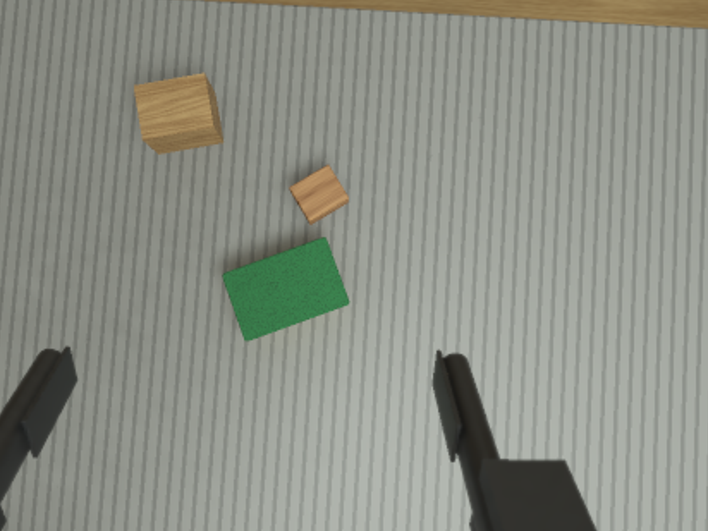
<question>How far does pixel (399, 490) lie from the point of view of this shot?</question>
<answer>Roughly 0.482 m</answer>
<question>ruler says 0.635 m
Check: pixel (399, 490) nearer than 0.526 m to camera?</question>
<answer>No</answer>
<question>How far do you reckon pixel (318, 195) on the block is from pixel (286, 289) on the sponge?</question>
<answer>Roughly 0.102 m</answer>
